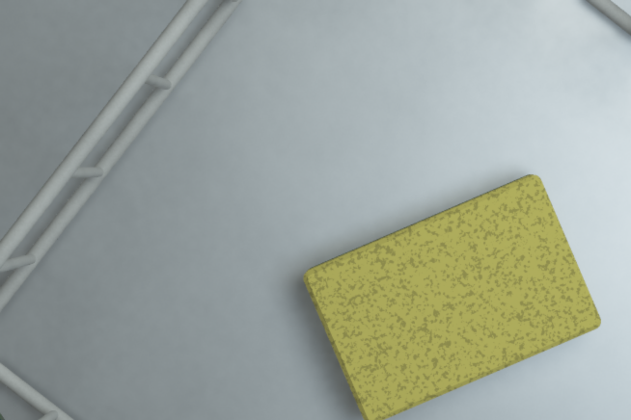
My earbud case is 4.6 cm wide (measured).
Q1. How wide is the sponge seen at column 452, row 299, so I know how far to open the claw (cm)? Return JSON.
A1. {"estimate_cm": 7.3}

